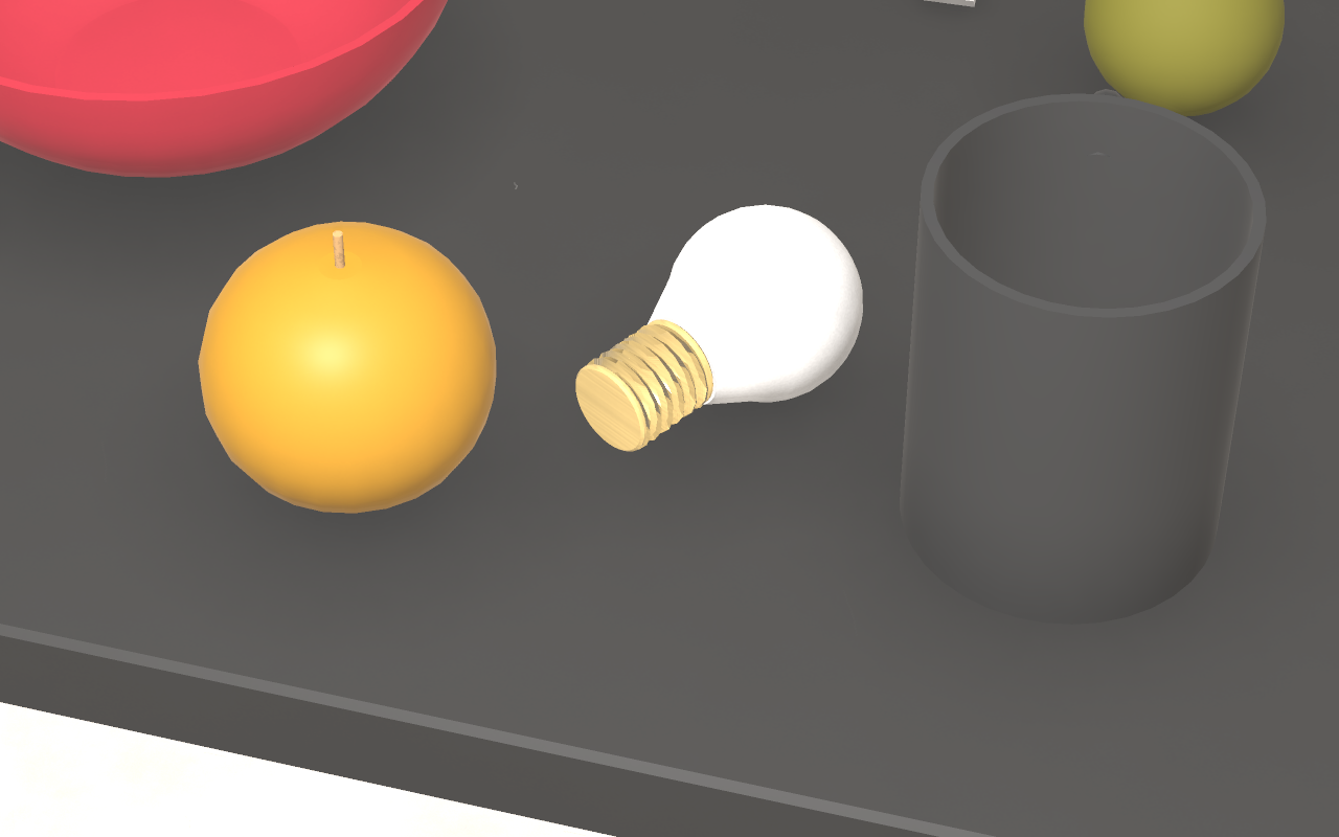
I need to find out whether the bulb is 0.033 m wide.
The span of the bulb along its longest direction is 0.074 m.
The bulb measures 0.044 m across.
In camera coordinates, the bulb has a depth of 0.901 m.
